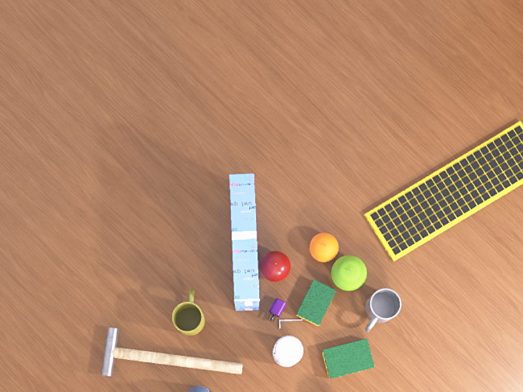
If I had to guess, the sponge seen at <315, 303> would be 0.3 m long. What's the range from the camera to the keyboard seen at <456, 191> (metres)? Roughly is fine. about 2.1 m
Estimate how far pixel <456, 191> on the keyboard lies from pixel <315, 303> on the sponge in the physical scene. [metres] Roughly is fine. about 0.4 m
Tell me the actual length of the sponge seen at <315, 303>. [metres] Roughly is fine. about 0.1 m
